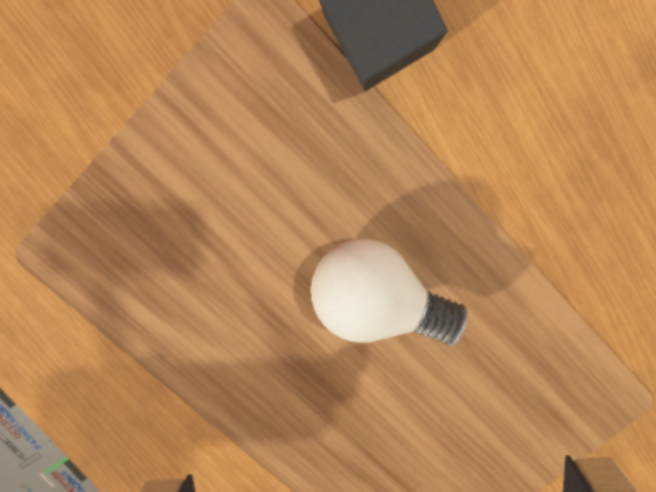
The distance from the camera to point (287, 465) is 31.3 cm.
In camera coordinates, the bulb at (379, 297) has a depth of 21.8 cm.
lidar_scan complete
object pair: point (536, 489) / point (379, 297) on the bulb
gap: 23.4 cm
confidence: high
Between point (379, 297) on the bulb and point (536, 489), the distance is 23.4 cm.
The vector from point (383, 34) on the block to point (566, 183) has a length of 15.7 cm.
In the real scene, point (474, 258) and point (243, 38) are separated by 20.6 cm, point to point.
